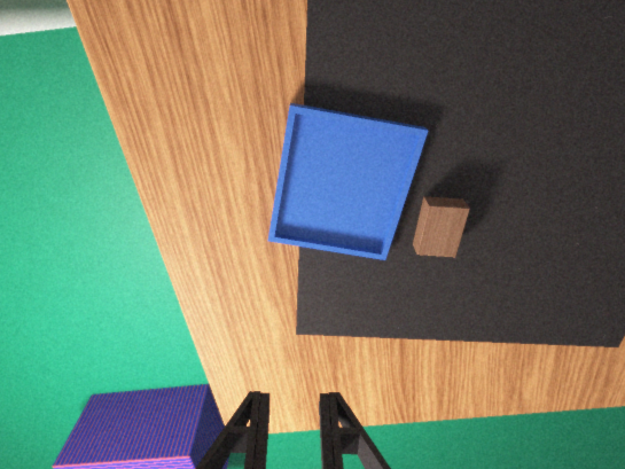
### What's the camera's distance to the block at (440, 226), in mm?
It's roughly 403 mm from the lens.

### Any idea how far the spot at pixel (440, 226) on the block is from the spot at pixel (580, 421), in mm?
It's about 1789 mm.

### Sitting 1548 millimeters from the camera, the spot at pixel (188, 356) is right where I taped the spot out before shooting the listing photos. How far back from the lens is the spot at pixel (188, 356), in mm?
That's given as 1548 mm.

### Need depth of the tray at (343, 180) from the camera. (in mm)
399 mm.

